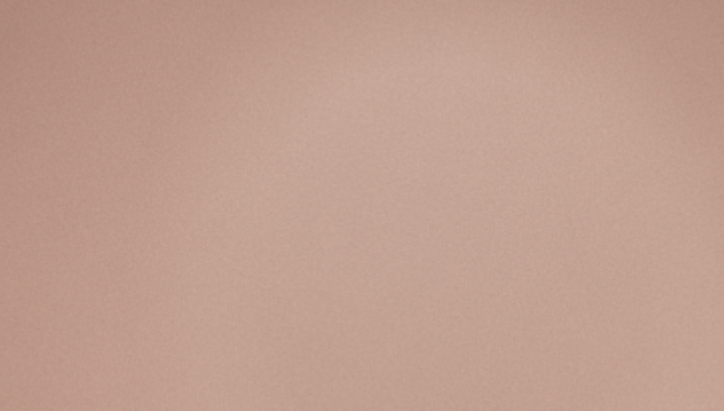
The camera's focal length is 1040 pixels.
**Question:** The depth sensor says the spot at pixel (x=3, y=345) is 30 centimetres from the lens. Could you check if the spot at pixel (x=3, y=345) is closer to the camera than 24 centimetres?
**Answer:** No.

